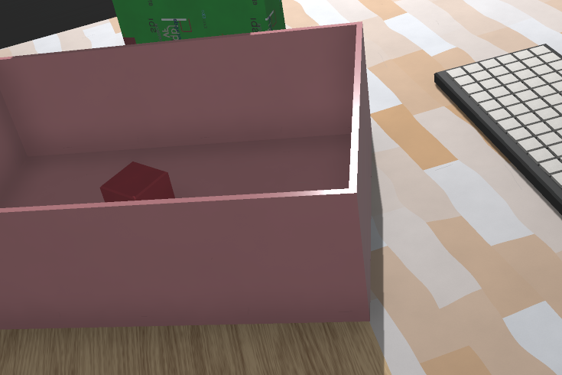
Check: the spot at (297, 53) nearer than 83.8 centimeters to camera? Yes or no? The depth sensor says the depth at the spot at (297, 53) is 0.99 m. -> No
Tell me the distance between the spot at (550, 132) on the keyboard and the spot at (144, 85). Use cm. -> Roughly 53.3 centimeters
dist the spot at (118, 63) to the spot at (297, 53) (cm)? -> Roughly 24.3 centimeters
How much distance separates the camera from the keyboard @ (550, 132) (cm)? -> Roughly 96.3 centimeters
